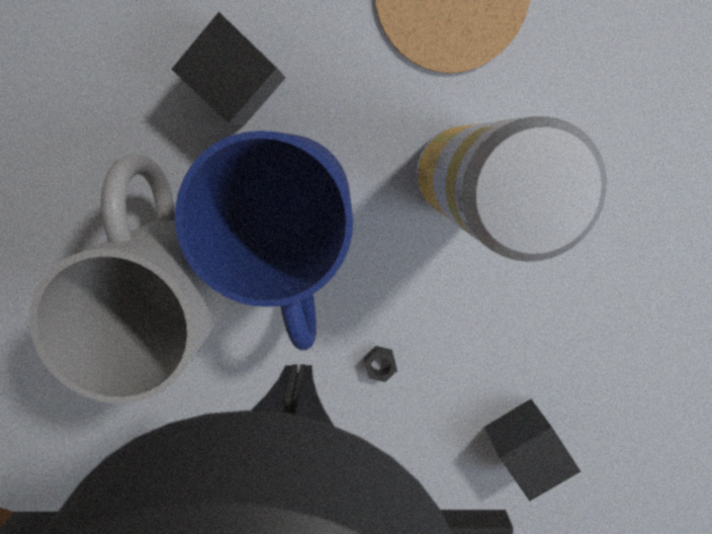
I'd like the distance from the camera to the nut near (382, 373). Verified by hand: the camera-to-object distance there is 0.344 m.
0.344 m
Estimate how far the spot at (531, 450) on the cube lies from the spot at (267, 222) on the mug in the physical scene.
0.211 m
